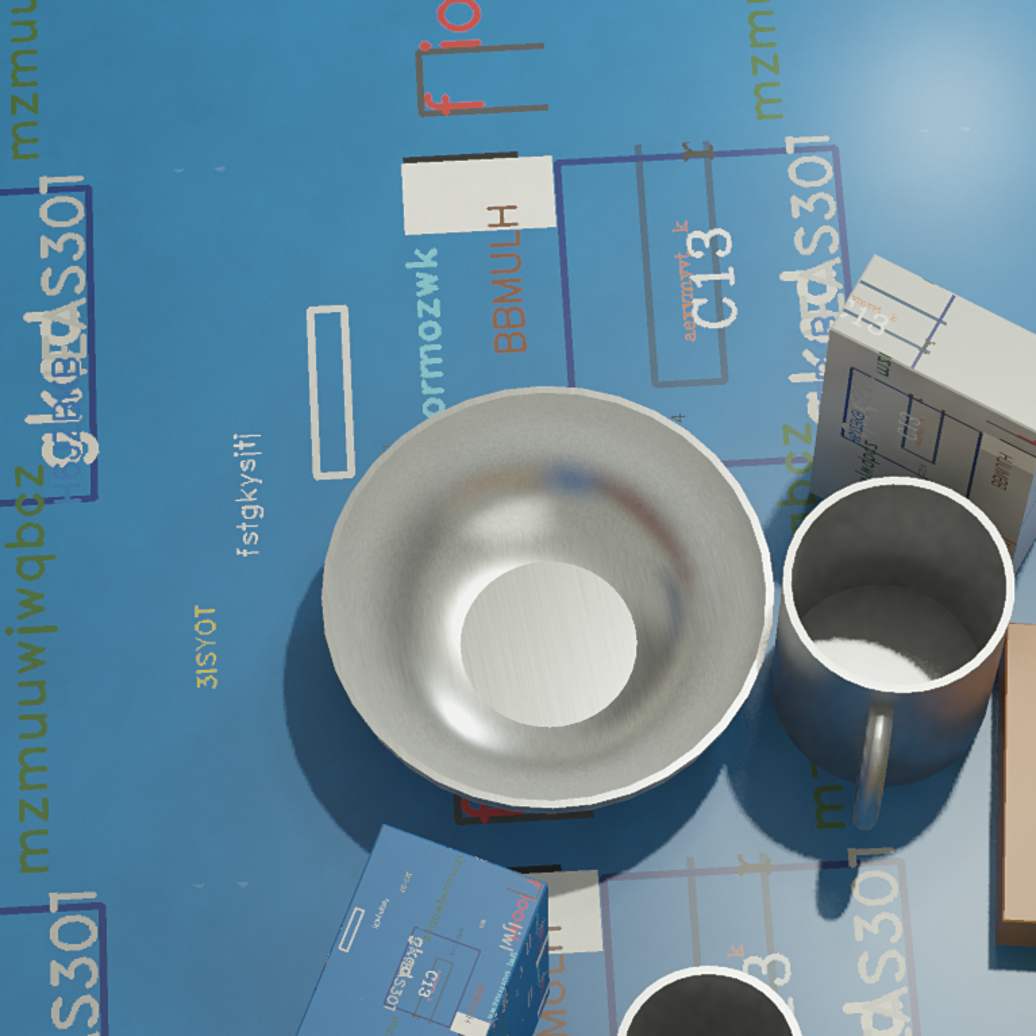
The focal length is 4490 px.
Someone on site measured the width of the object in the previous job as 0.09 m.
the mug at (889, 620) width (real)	0.09 m
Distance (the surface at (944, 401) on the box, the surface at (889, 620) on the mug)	0.15 m
